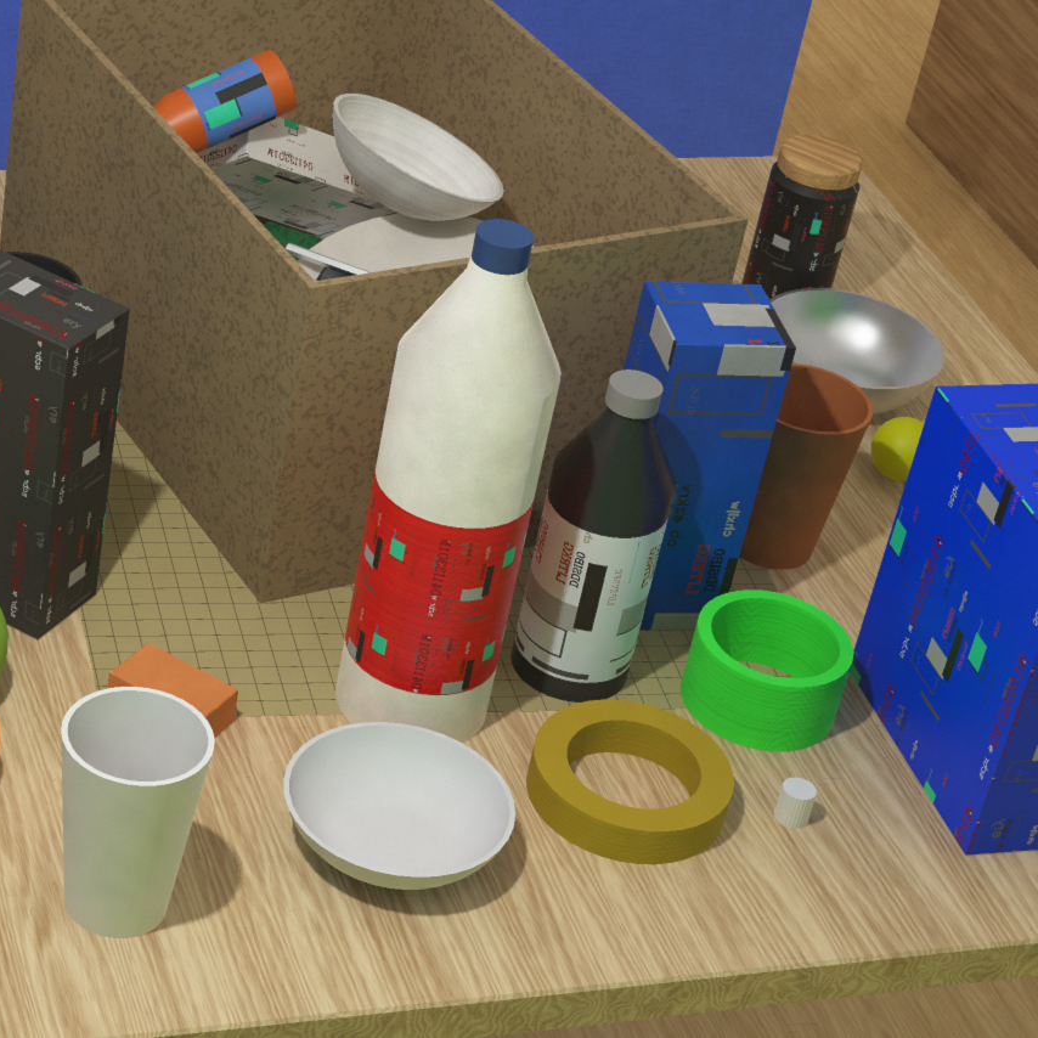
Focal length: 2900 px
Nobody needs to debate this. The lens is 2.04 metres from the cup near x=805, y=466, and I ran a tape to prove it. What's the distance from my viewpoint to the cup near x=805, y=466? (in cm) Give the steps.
Distance from the camera = 204.0 cm (given)
There's nothing to calculate: the depth is 204.0 cm.
